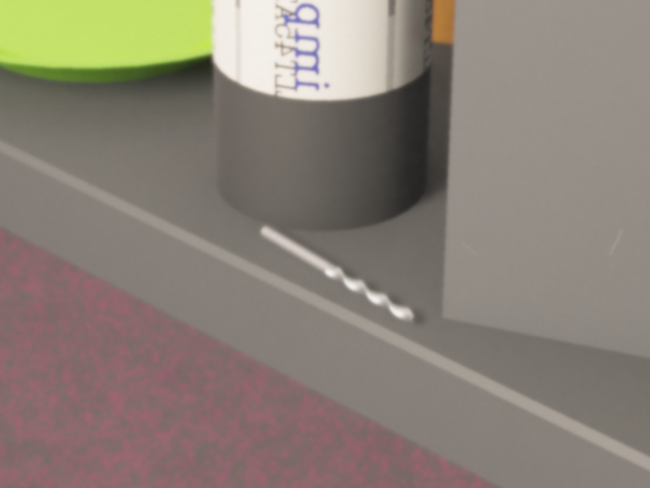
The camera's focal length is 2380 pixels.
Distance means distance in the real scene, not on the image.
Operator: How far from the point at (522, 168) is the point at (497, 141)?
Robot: 0.9 centimeters or so.
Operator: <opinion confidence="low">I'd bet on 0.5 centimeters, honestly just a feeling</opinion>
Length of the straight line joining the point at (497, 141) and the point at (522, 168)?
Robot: 0.9 centimeters
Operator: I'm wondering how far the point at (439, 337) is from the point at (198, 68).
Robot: I'd say 17.2 centimeters.
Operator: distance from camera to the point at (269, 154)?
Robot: It's roughly 64.1 centimeters from the lens.
